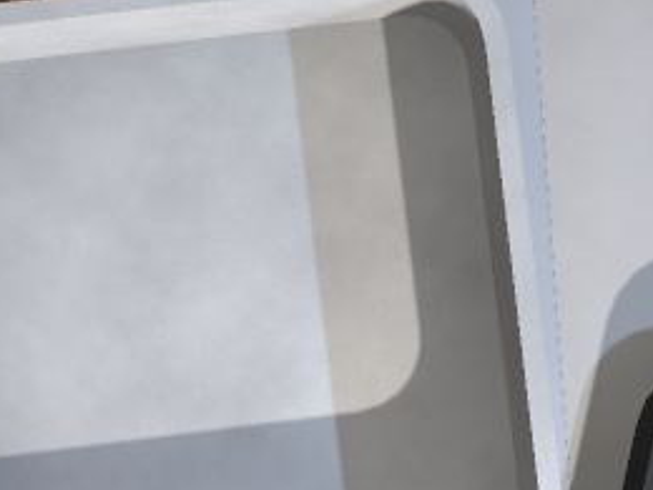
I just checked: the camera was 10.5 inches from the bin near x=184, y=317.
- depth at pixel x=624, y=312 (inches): 10.2
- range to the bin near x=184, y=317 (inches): 10.5
